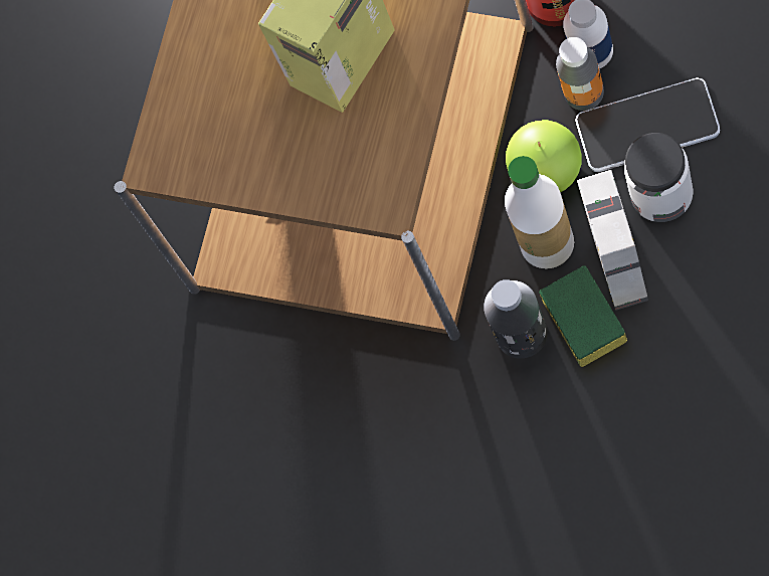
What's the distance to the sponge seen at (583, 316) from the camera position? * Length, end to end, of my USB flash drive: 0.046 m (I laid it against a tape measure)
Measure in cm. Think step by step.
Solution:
Actual size ≈ 9.6 cm
Edge pixels: (561, 278), (605, 353)
Size in the image = √((605 - 561)² + (353 - 278)²) = 87 px
Focal length ≈ 2810 px
Distance = focal length · actual size / size in the image = 2810 · 9.6 / 87 = 310.1 cm
